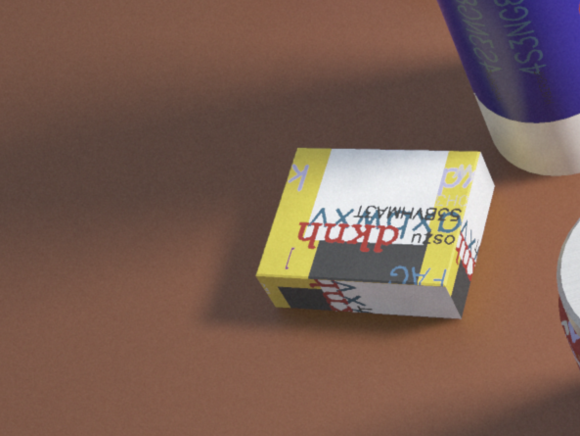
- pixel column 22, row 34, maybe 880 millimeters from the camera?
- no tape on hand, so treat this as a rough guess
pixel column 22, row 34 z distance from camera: 941 millimeters
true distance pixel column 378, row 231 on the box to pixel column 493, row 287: 57 millimeters
